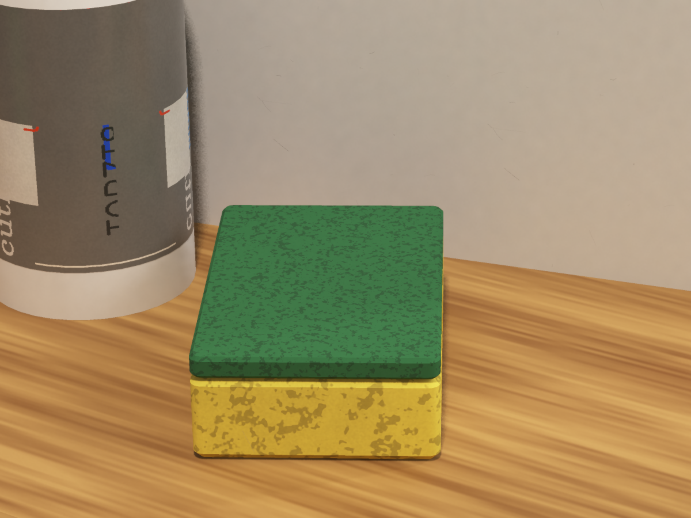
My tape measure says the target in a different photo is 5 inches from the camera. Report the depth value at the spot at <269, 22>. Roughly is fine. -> about 28 inches
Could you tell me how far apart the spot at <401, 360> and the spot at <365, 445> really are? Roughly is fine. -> about 1 inch
